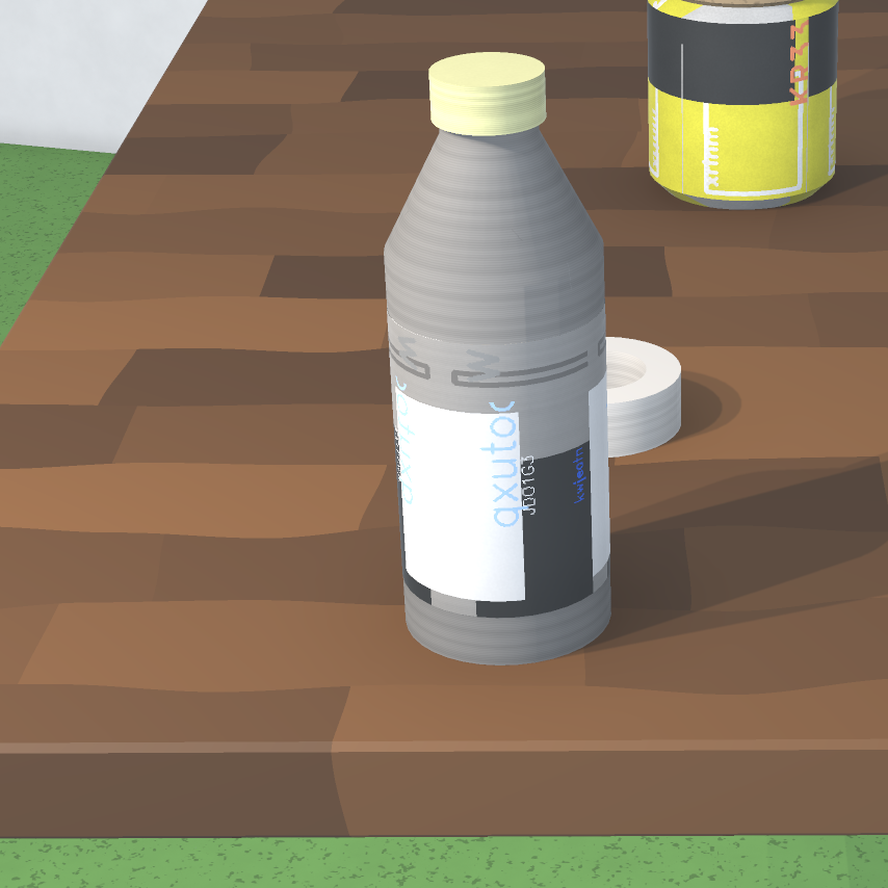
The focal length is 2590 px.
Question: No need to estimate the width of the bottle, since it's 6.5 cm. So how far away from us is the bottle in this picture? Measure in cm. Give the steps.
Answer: Real size = 6.5 cm, as given
Opposite edges: (389, 361), (606, 355)
Size in the image = sqrt((606 - 389)**2 + (361 - 355)**2) = 217 px
Depth = focal length * real size / size in the image = 2590 * 6.5 / 217 = 77.6 cm
